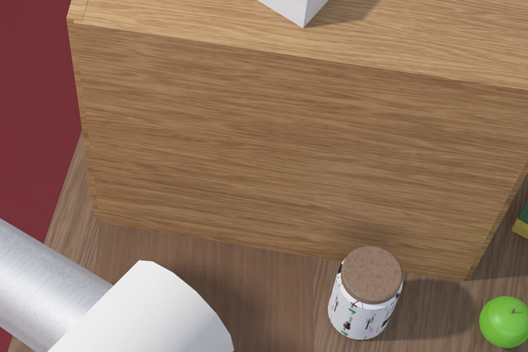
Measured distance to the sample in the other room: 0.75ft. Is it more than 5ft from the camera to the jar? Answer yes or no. No.
